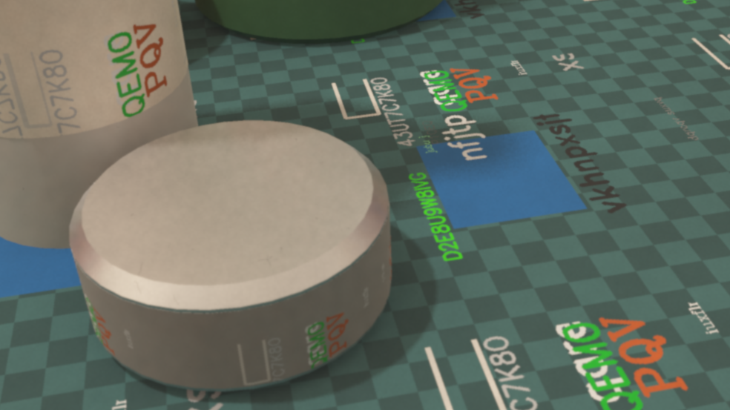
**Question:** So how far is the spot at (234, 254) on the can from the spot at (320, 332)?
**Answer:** about 1.1 inches

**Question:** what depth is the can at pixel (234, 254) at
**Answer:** about 8.9 inches

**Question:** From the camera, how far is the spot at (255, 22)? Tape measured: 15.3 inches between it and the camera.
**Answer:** 15.3 inches

